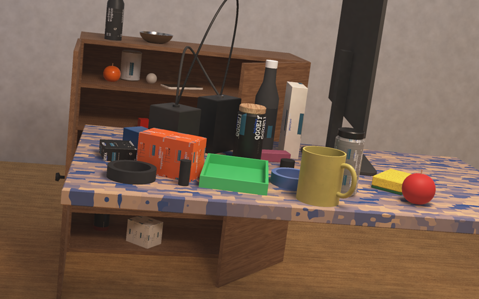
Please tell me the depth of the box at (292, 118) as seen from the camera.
1.79 m from the camera.
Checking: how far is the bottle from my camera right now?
Estimated at 1.81 m.
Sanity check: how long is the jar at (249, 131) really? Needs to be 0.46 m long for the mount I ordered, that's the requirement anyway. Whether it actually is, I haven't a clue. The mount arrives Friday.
0.12 m or so.
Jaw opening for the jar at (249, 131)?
roughly 0.07 m
